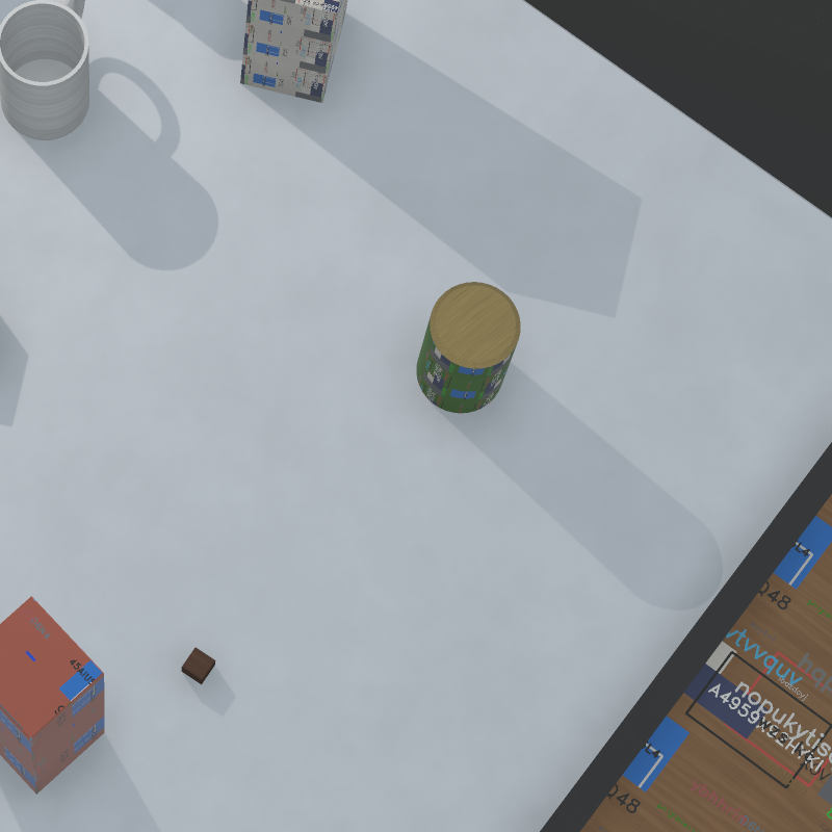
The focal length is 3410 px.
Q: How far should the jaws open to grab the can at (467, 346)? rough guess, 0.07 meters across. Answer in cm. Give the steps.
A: Distance from the camera ≈ 246.5 cm
Edges: (425, 333), (510, 361)
Apparent size = √((510 - 425)² + (361 - 333)²) = 89 px
Physical size = distance from the camera × apparent size / focal length = 246.5 × 89 / 3410 = 6.4 cm
